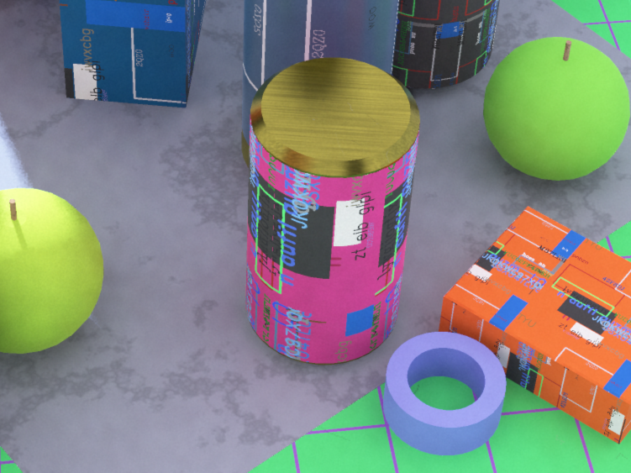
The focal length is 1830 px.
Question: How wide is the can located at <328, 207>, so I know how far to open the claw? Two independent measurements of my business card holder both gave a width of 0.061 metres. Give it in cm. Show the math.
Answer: Distance ≈ 72.4 cm
Opposite edges: (248, 208), (409, 212)
Span in pixels = √((409 − 248)² + (212 − 208)²) = 161 px
Physical span = distance × span in pixels / focal length = 72.4 × 161 / 1830 = 6.4 cm
